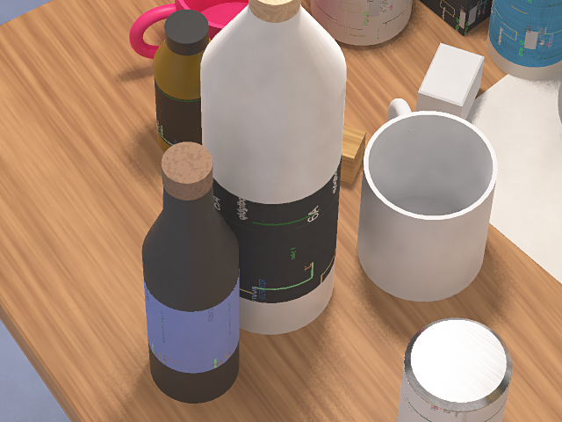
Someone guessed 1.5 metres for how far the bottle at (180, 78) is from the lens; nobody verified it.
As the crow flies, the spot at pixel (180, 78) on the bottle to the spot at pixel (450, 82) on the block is 0.2 metres.
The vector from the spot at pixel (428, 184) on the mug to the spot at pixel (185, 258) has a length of 0.27 metres.
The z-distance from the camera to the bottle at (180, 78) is 1.47 metres.
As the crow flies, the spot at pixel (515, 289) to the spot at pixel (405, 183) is 0.11 metres.
